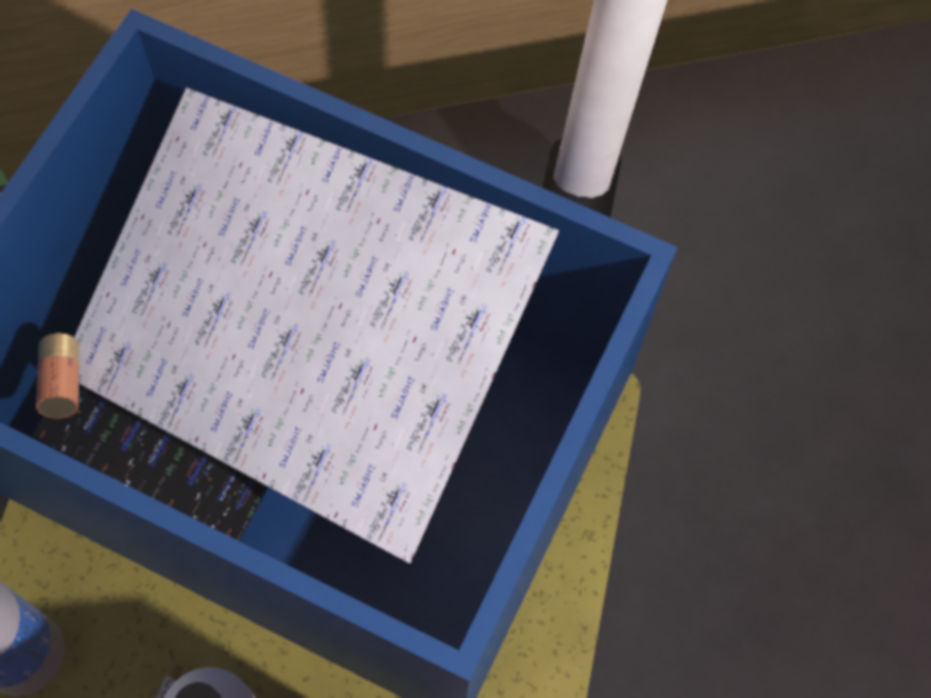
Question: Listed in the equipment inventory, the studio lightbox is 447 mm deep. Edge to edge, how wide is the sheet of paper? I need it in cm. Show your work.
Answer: Depth ≈ 85.5 cm
Edge pixels: (234, 467), (372, 160)
Span in pixels = √((372 - 234)² + (467 - 160)²) = 337 px
Focal length ≈ 1380 px
True span = depth · span in pixels / focal length = 85.5 · 337 / 1380 = 20.9 cm
